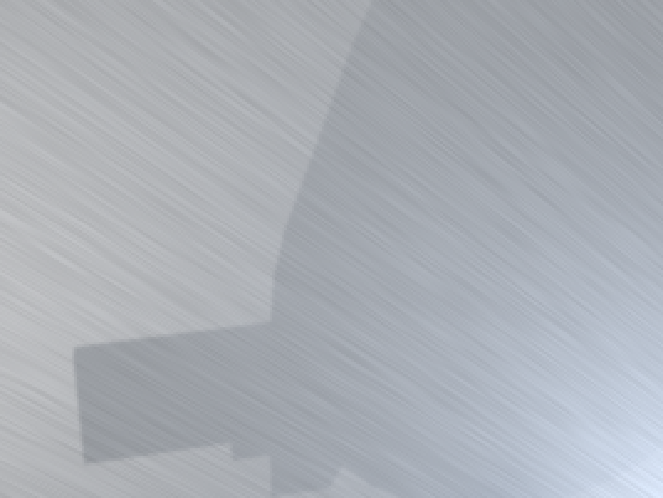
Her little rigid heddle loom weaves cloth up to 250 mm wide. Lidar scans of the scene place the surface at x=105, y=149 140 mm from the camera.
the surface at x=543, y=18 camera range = 148 mm
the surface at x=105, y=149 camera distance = 140 mm
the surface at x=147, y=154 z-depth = 141 mm
